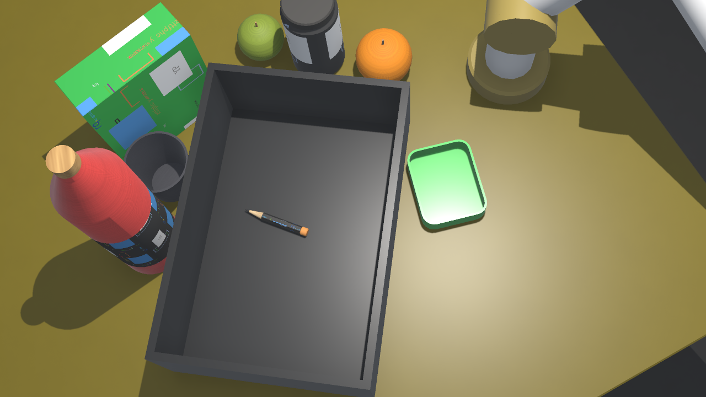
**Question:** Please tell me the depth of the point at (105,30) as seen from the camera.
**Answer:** 121.4cm

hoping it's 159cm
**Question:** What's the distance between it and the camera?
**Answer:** 121.4cm

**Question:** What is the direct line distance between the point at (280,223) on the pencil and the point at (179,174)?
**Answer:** 16.3cm

